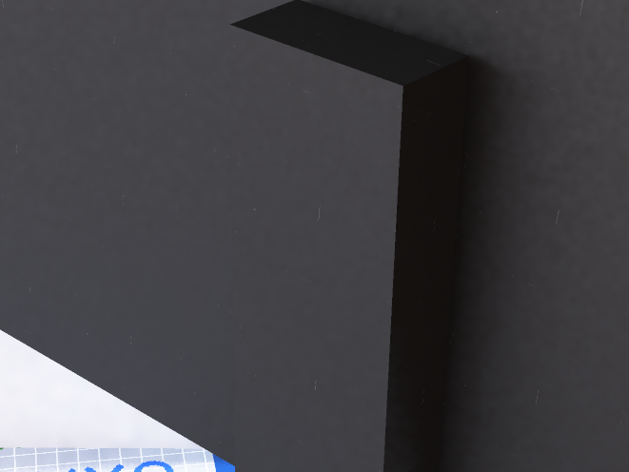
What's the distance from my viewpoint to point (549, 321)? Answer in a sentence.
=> Point (549, 321) is at a depth of 0.38 meters.
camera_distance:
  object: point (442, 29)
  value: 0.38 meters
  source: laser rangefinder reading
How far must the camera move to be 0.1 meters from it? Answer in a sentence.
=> It works out to 0.28 meters.
